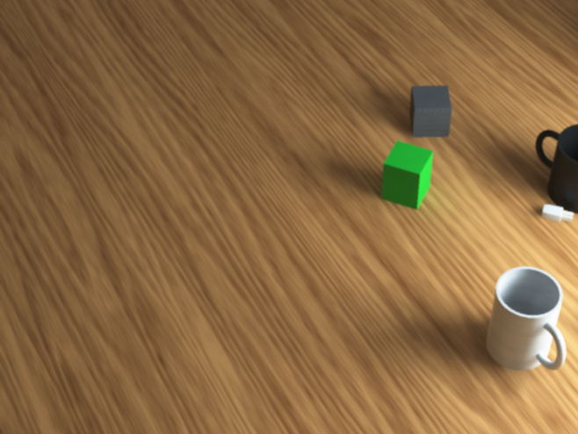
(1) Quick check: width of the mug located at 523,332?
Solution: About 3 inches across.
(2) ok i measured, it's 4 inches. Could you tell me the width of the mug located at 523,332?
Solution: 4 inches
